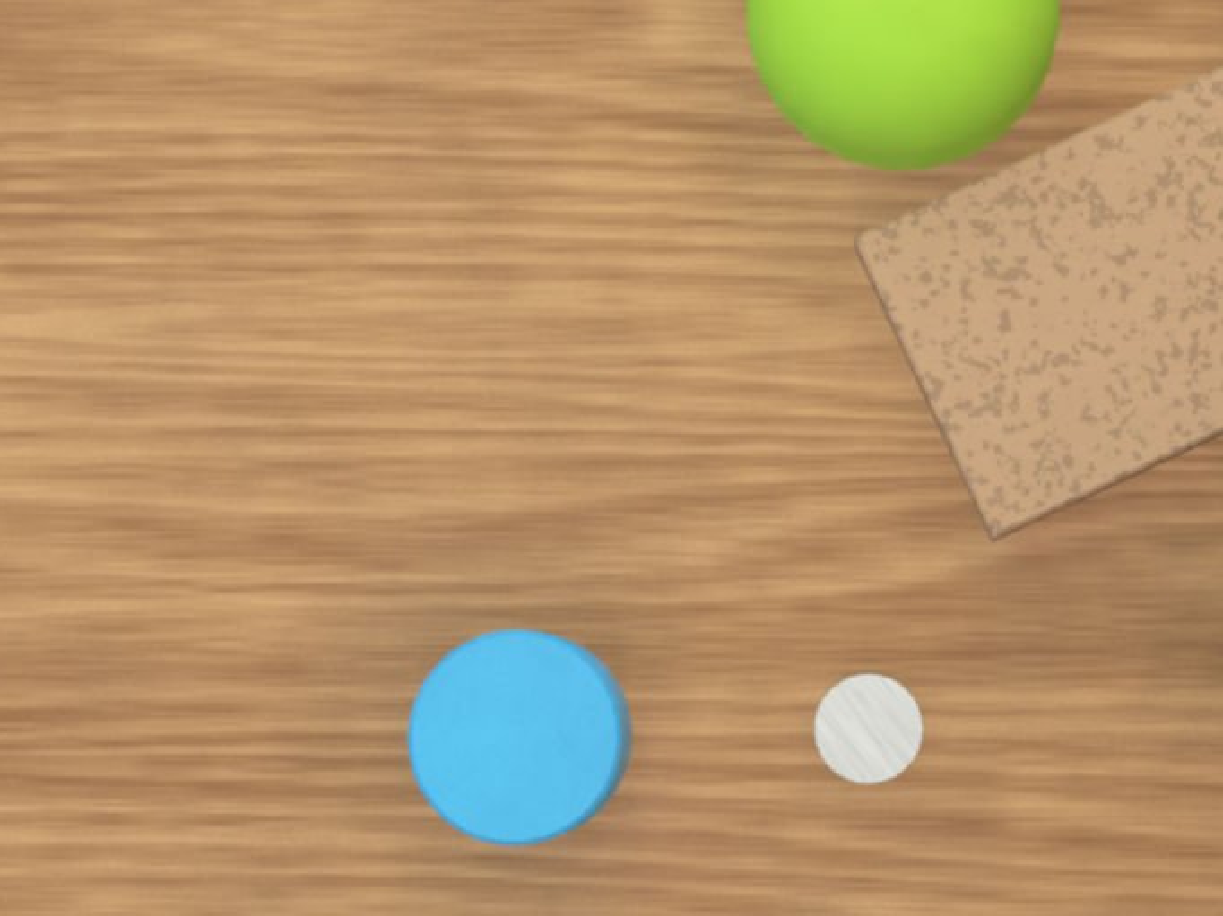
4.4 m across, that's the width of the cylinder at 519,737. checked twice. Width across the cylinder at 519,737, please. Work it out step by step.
4.4 m can't be right, so I'll go by the picture.
Depth ≈ 70.1 cm
Endpoints: (409, 737), (632, 737)
Size in the image = 632 - 409 = 223 px
Focal length ≈ 3530 px
True size = depth · size in the image / focal length = 70.1 · 223 / 3530 = 4.4 cm
